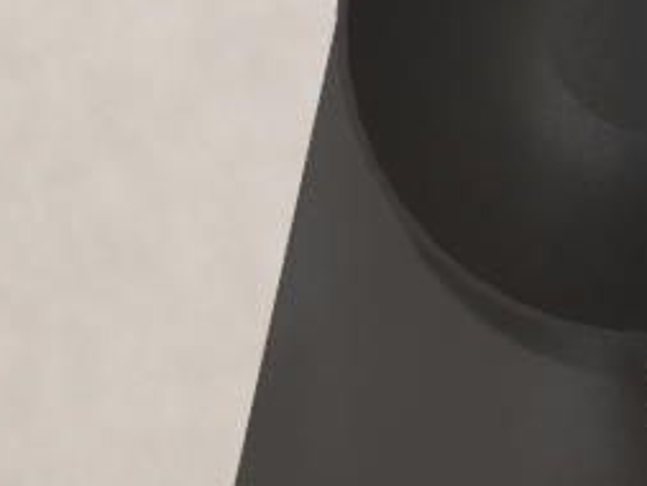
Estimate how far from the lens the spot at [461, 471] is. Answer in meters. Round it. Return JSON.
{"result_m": 0.43}
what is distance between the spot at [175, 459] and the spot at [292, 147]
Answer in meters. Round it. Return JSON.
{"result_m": 0.35}
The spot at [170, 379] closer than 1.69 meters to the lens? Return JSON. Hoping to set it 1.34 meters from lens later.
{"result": true}
